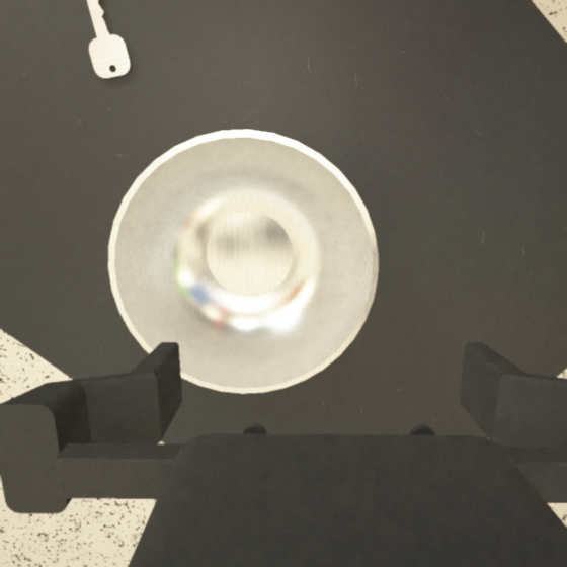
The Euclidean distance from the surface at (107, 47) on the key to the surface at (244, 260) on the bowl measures 0.142 meters.
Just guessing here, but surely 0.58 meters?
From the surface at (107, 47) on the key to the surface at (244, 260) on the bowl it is 0.142 meters.
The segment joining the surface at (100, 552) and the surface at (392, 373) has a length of 0.266 meters.
